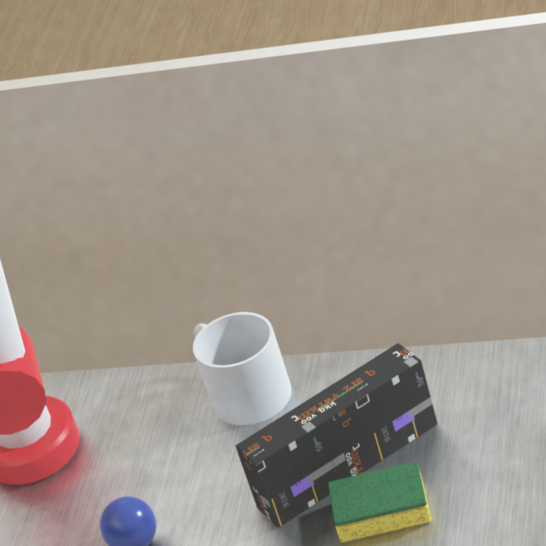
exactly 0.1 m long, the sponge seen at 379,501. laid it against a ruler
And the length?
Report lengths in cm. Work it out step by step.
Real size = 10.0 cm (as stated)
Answer: 10.0 cm
